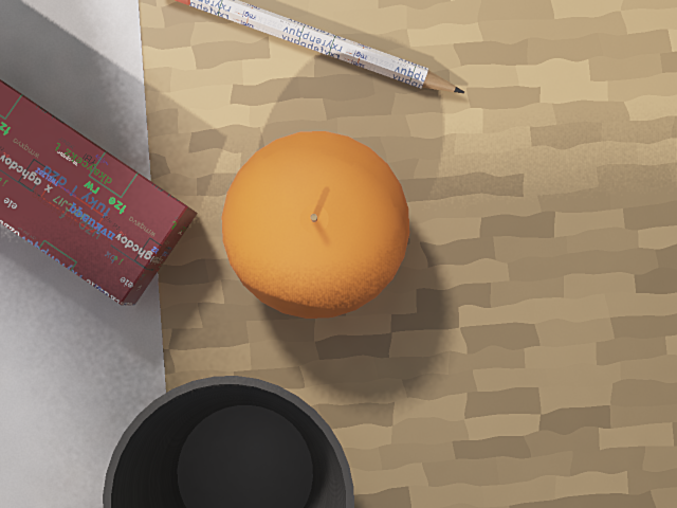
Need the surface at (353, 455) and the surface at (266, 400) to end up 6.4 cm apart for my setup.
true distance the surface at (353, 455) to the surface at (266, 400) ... 6.2 cm
